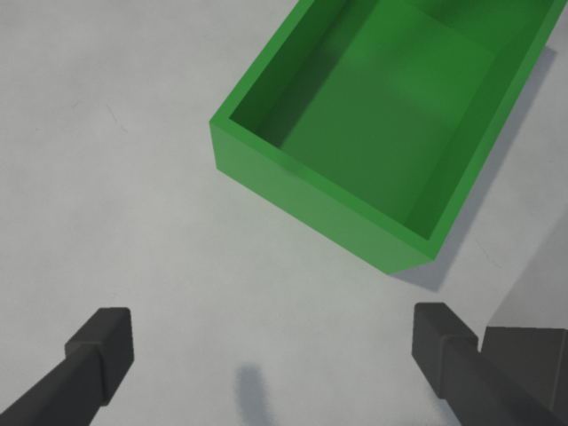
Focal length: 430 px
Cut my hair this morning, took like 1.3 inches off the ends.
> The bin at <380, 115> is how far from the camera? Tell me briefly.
Estimated at 12.1 inches.
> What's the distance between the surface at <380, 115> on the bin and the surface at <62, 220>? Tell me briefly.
Looks like 8.9 inches.
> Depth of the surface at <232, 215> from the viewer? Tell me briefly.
Depth: 11.1 inches.
